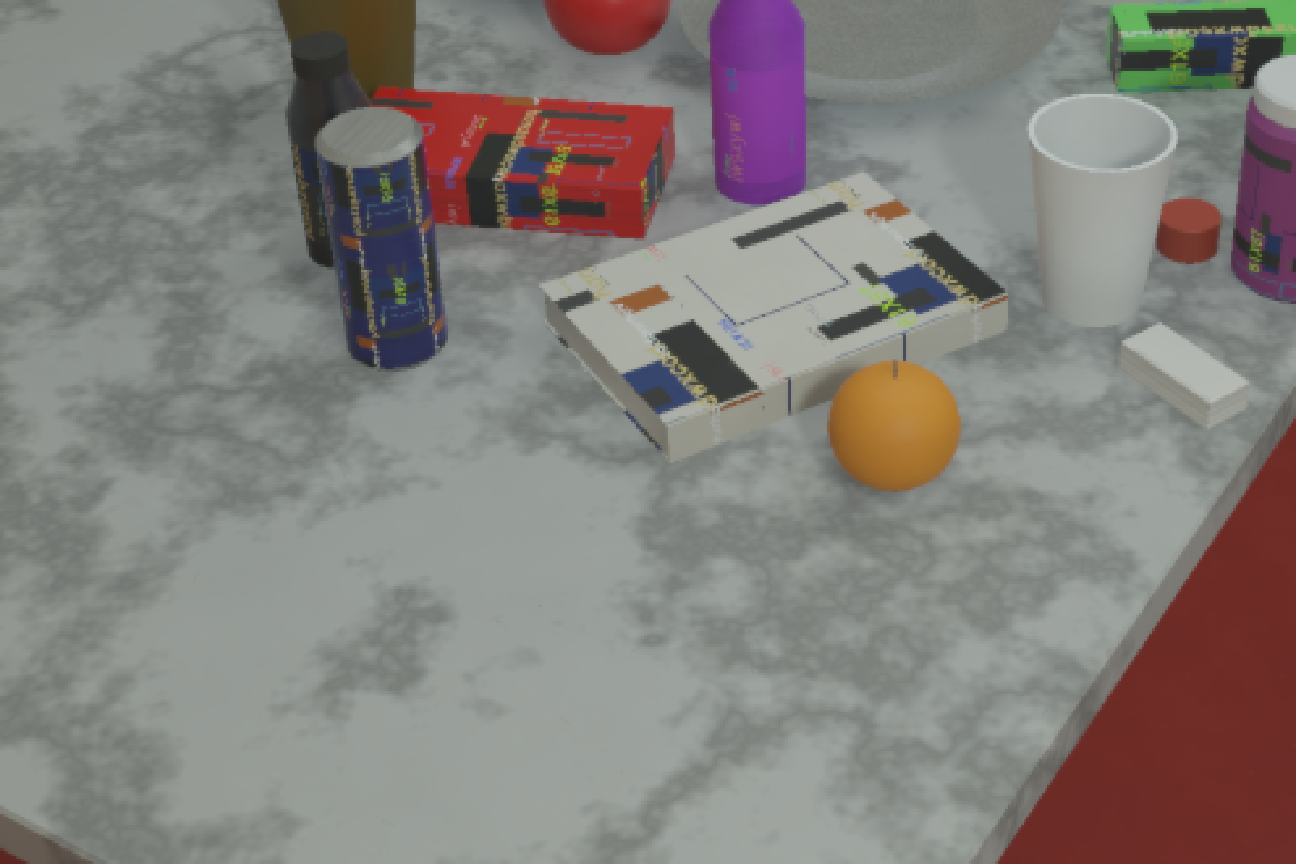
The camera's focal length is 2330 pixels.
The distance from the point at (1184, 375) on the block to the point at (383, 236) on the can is 409 mm.
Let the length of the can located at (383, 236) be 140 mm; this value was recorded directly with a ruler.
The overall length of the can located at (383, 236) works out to 140 mm.
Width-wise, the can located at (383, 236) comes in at 50 mm.
